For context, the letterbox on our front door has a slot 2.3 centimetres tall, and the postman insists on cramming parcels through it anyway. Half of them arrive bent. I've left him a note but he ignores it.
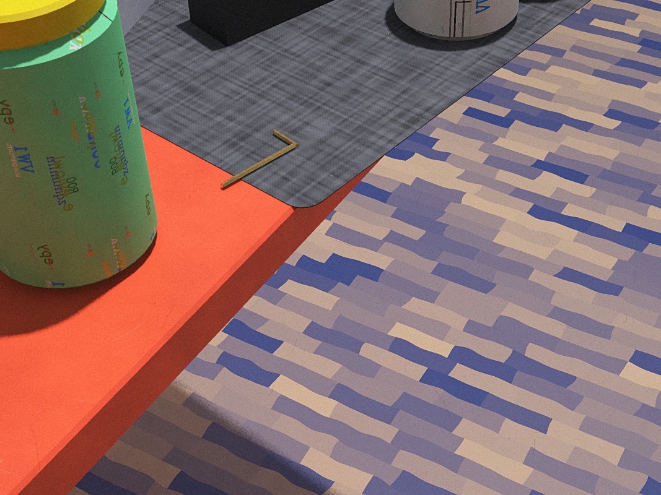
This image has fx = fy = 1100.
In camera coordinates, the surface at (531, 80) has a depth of 202.5 centimetres.
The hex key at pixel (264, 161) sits 57.8 centimetres from the camera.
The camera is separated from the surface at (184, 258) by 52.8 centimetres.
